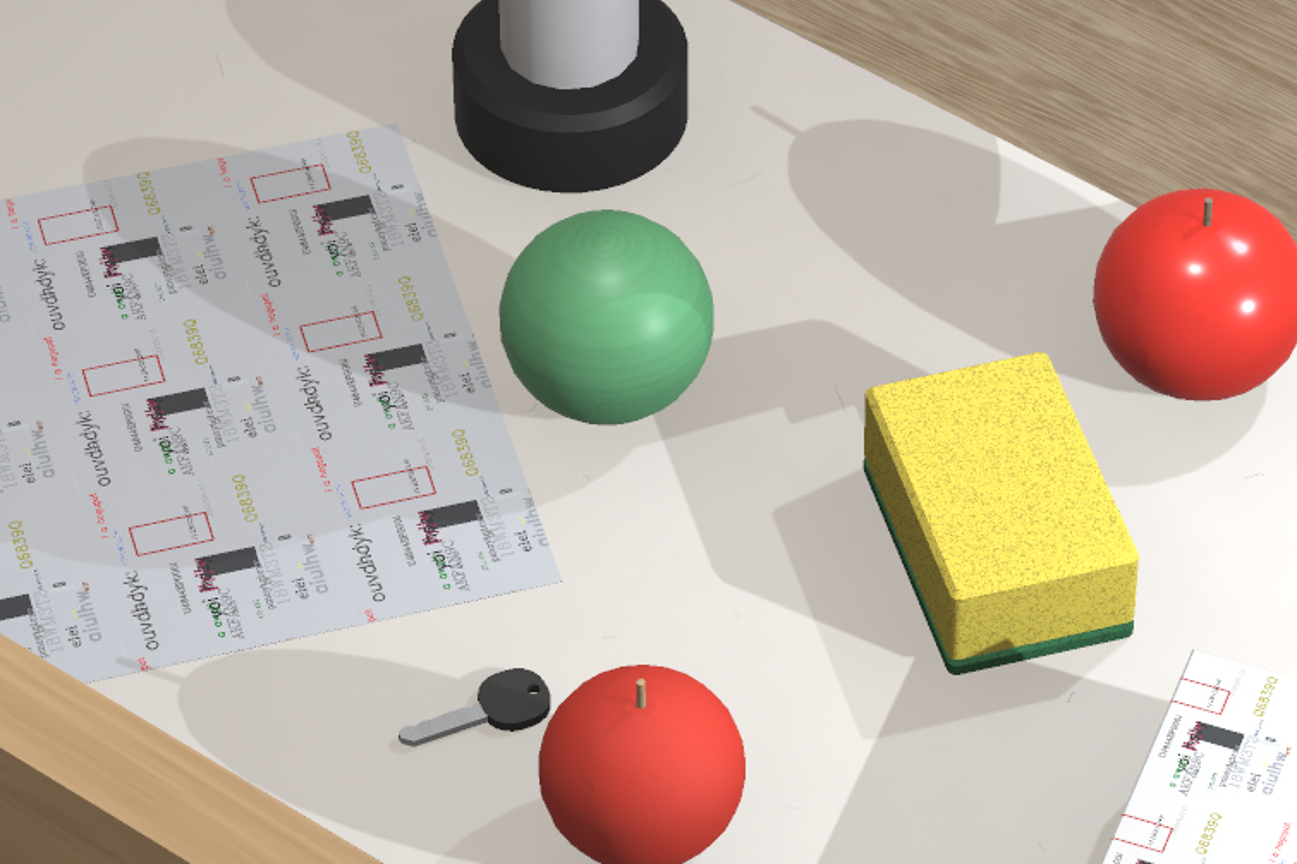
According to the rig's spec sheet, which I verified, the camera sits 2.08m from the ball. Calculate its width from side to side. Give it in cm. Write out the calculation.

Depth: about 208.0 cm (as stated)
Edge pixels: (500, 317), (713, 317)
Apparent span = 713 - 500 = 213 px
Focal length: about 6040 px
Real span = depth * apparent span / focal length = 208.0 * 213 / 6040 = 7.3 cm
